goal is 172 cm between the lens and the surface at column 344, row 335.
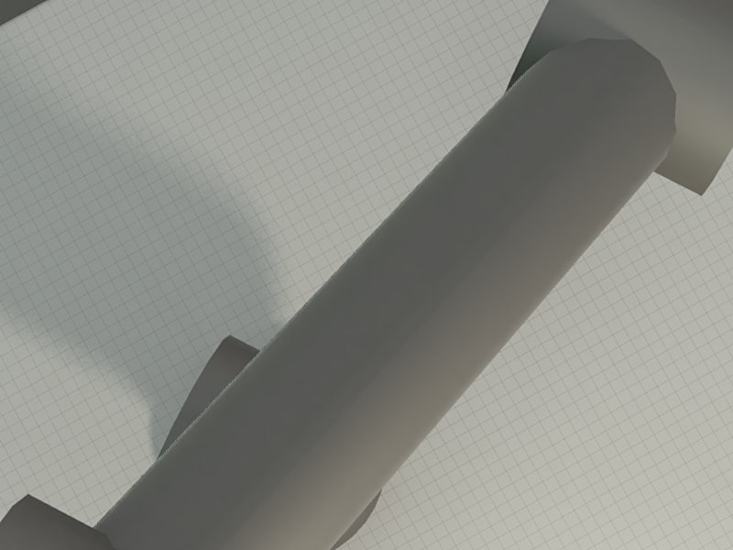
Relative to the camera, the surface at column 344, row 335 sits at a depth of 87 cm.
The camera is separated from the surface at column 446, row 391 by 90 cm.
